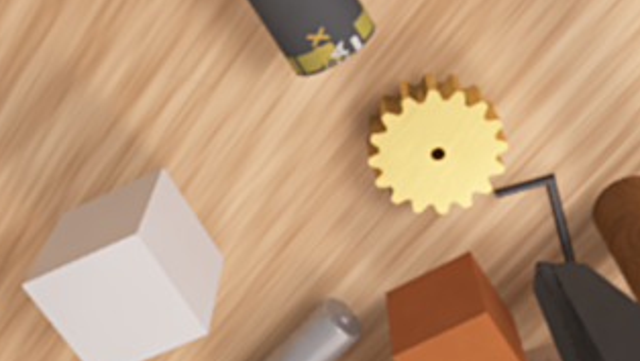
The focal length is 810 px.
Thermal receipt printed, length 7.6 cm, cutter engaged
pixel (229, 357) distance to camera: 37.5 cm
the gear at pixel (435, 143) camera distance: 30.1 cm
